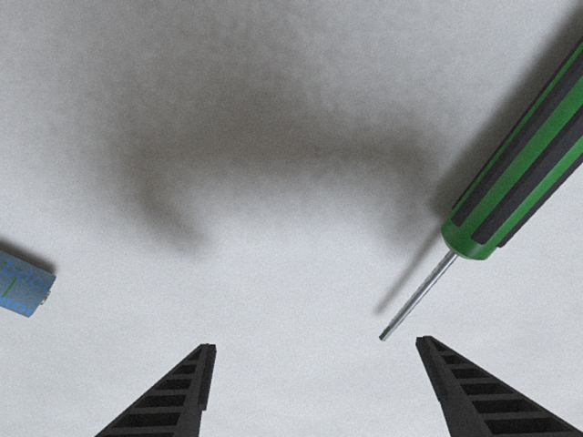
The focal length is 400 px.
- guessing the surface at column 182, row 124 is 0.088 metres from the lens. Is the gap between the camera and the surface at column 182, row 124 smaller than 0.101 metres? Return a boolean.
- false
